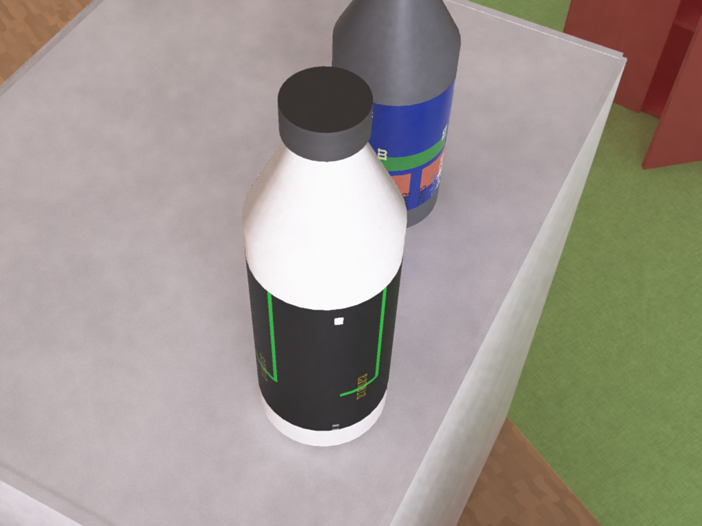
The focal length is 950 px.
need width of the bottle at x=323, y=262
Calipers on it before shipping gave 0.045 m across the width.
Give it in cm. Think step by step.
Actual size = 4.5 cm (your figure)
There's nothing to calculate: the width is 4.5 cm.
